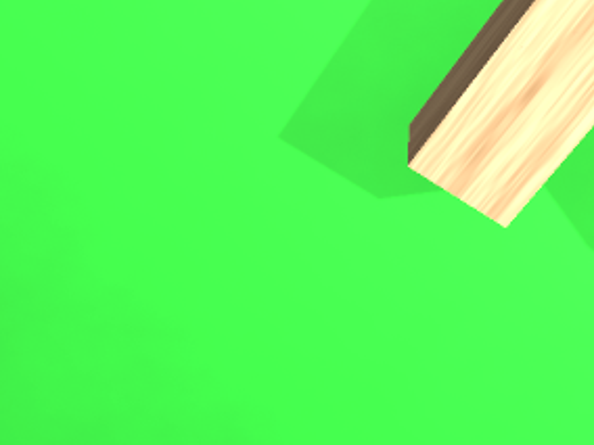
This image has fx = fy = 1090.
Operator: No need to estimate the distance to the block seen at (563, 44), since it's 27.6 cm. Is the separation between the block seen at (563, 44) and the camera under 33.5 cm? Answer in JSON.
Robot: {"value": true}
